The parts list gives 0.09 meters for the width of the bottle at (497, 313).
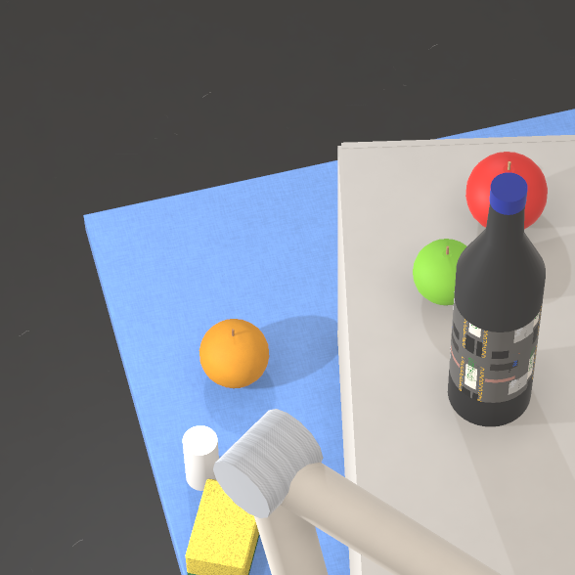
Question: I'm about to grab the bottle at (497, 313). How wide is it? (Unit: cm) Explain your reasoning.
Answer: Real size = 9.0 cm (given)
Answer: 9.0 cm
